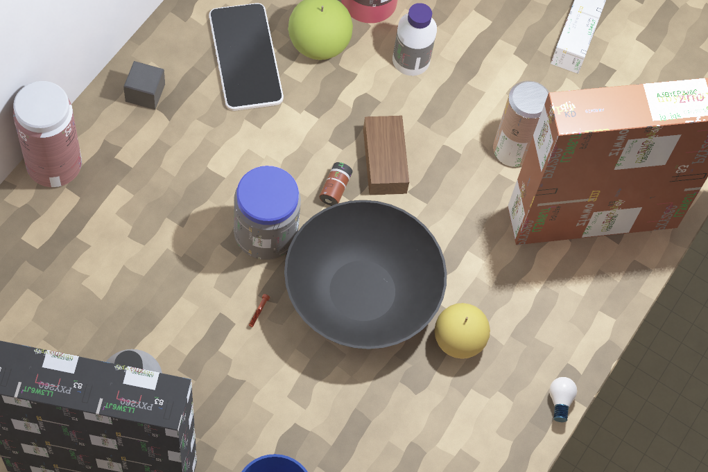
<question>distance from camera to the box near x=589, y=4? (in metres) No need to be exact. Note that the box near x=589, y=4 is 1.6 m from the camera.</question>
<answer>1.6 m</answer>
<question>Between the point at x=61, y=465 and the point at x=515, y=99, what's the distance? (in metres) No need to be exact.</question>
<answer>0.5 m</answer>
